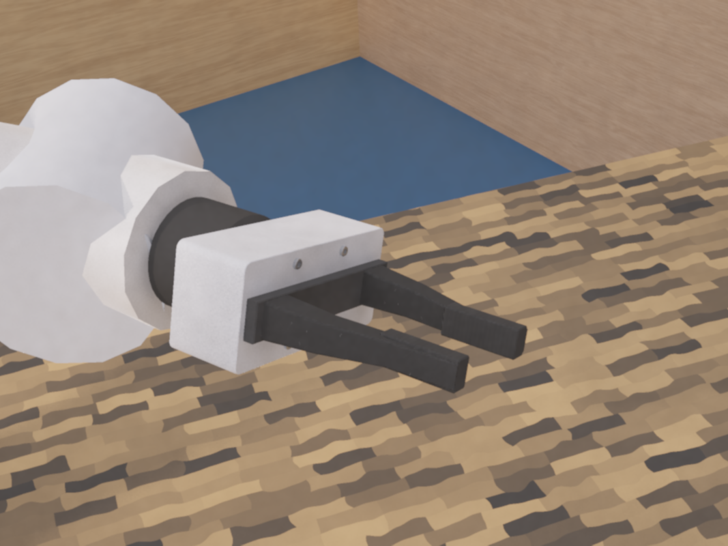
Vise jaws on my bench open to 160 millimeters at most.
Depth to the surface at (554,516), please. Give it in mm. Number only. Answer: 646
